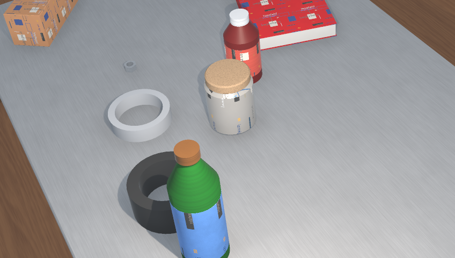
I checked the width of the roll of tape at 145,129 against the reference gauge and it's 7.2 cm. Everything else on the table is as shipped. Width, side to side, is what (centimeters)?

The stated value is 7.2 cm.

